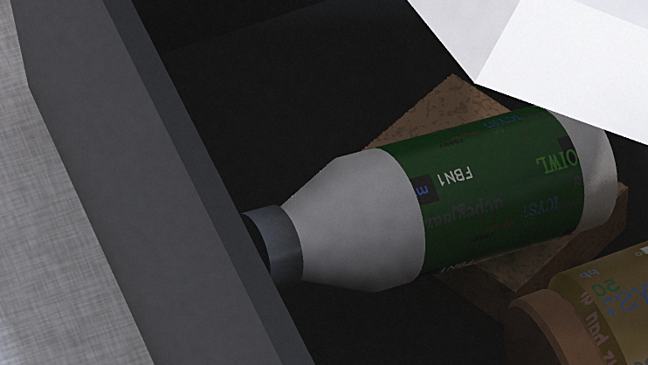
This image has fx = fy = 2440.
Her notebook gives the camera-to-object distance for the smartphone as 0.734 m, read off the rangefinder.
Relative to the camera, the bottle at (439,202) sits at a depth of 0.87 m.
